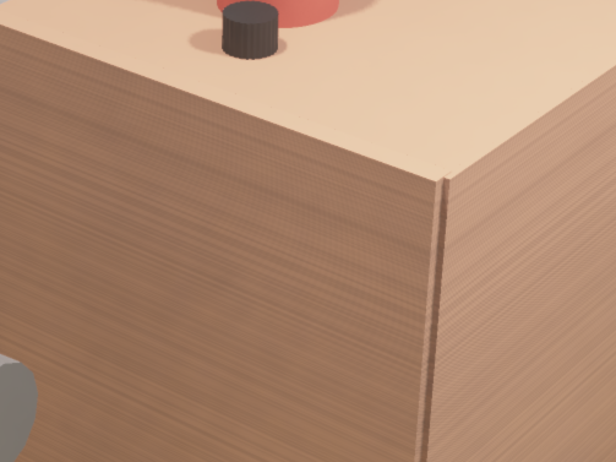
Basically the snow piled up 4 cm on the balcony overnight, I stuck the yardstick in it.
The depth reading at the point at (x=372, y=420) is 104.6 cm.
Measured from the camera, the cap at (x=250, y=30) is 106 cm away.
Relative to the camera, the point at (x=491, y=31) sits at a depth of 111 cm.
